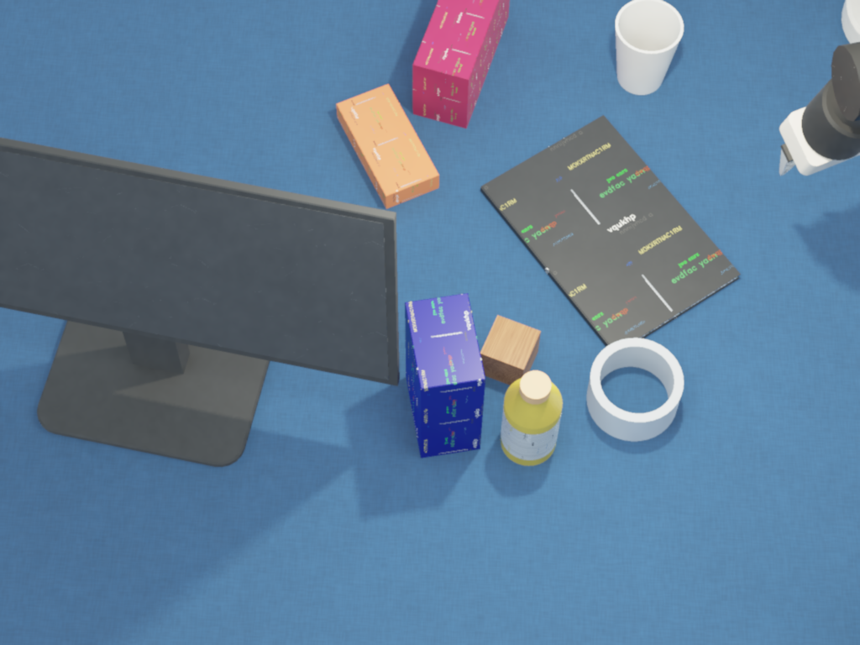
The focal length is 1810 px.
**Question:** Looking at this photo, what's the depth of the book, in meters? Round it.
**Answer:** 2

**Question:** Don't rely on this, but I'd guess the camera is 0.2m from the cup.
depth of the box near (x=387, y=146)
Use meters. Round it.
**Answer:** 2

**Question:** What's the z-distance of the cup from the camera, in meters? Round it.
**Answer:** 2

